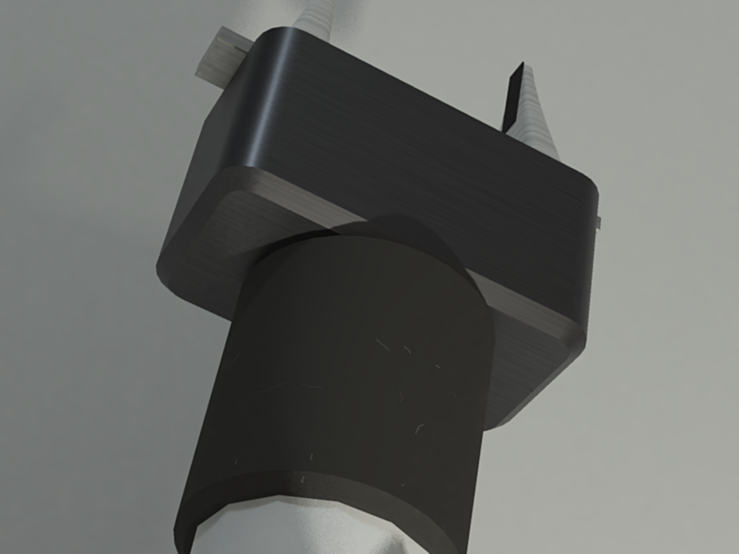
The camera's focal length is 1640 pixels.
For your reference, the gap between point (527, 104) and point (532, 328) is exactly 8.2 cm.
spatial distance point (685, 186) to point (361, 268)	24.4 cm
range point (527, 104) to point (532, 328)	8.2 cm
